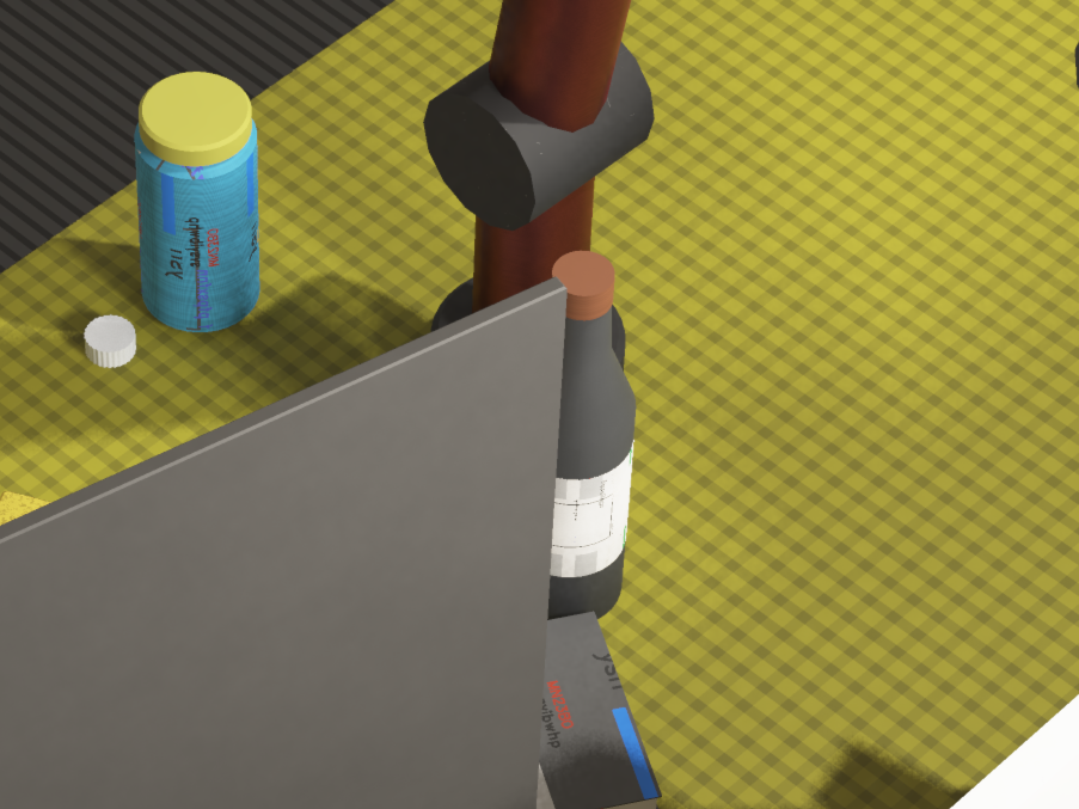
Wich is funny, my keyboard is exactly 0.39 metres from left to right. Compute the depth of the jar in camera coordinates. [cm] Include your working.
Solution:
Physical span: about 6.3 cm
Opposite edges: (137, 203), (257, 200)
Span in the image = sqrt((257 - 137)^2 + (203 - 200)^2) = 120 px
Focal length: about 4390 px
Distance = focal length * physical span / span in the image = 4390 * 6.3 / 120 = 230.5 cm
